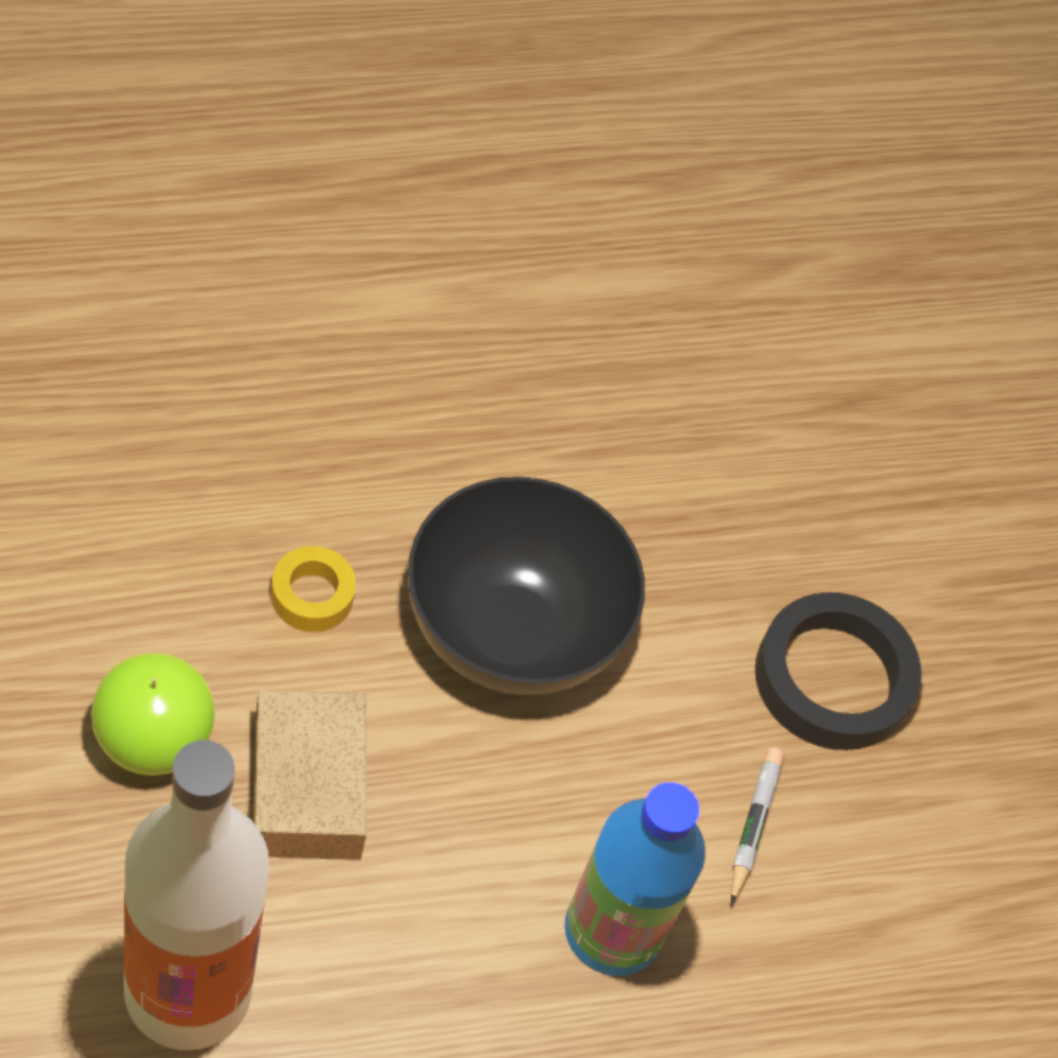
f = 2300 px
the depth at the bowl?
1.54 m
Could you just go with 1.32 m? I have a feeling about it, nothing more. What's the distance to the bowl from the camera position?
1.54 m
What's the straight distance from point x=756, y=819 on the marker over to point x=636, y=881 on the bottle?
0.19 m
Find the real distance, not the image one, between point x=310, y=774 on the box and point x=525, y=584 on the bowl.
0.22 m
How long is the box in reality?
0.1 m
